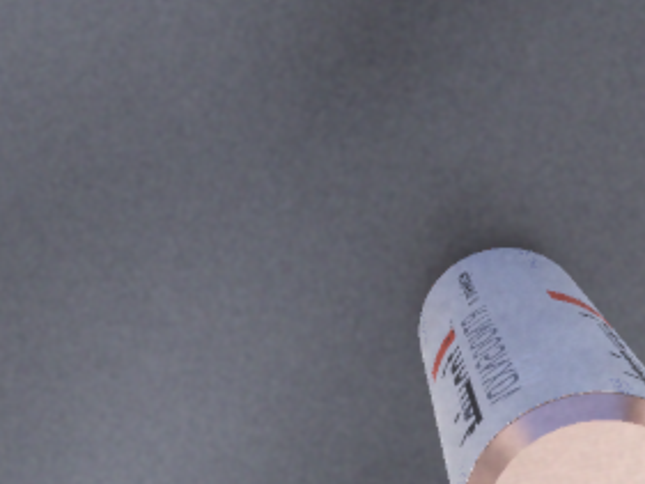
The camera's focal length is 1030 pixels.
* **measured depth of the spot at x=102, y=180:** 32.3 cm
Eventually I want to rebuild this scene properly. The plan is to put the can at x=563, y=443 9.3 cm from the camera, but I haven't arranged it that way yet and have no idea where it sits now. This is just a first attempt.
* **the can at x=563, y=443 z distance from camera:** 19.6 cm
